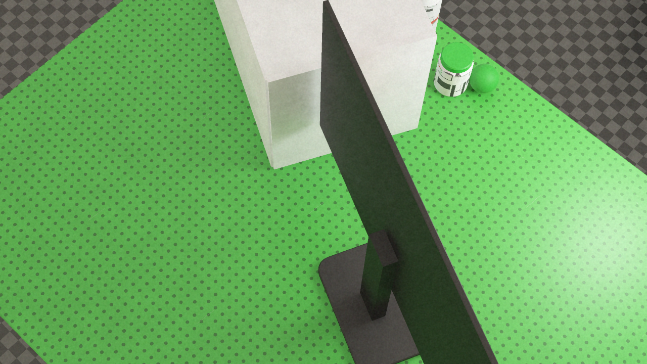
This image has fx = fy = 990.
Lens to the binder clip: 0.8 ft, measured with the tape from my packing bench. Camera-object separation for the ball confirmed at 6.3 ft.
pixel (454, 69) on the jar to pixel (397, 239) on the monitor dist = 1.7 ft
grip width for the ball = 0.2 ft
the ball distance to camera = 6.3 ft
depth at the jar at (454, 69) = 6.1 ft
